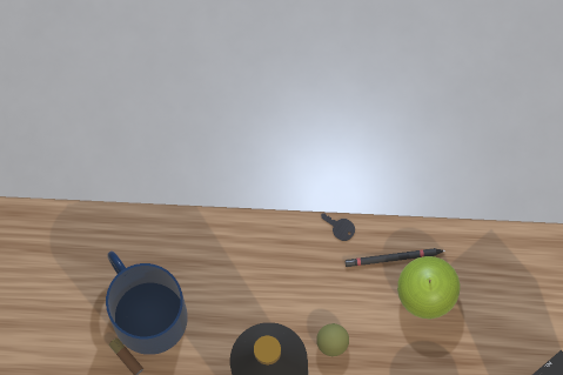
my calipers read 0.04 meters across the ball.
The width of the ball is 0.04 meters.
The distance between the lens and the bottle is 3.32 meters.
